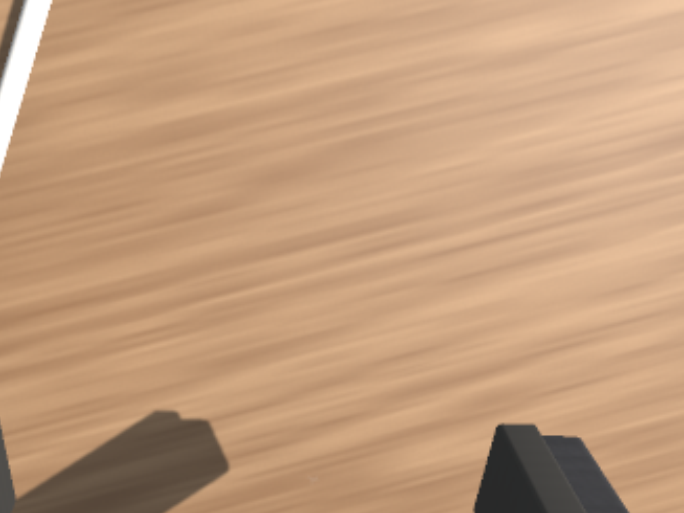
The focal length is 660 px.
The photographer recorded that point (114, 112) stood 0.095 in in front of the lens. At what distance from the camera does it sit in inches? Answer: It looks closer to 4.7 in, so I'd double-check that 0.095 in.
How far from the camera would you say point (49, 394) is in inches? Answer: 4.7 in
